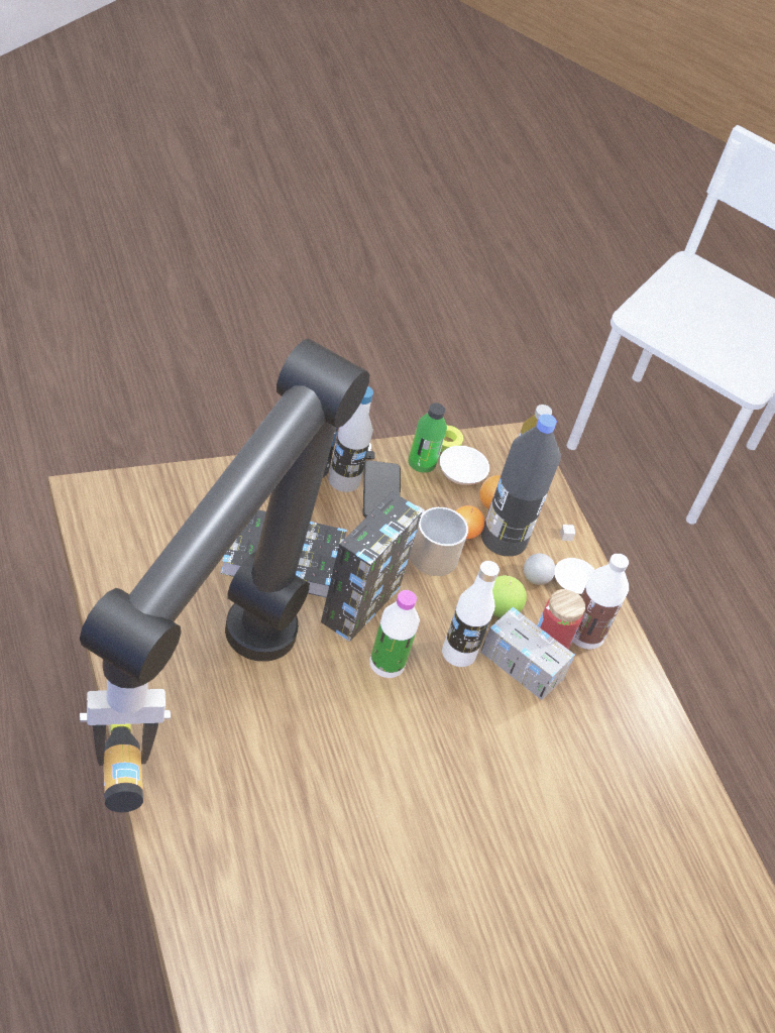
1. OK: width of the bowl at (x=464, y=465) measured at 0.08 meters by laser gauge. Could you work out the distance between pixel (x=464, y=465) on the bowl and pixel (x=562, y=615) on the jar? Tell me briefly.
Straight line: 0.41 meters.
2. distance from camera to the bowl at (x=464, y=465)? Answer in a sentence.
That's 2.44 meters.
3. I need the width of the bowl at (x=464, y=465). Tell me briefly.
0.08 meters
